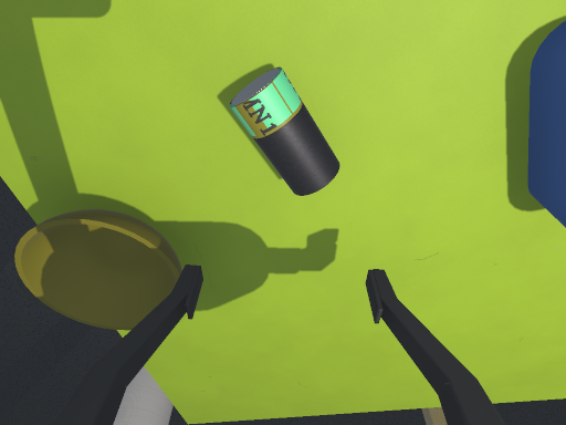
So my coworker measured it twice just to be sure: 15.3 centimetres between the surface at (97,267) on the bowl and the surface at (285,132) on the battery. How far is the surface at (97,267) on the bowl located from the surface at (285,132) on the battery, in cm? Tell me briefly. The answer is 15.3 centimetres.
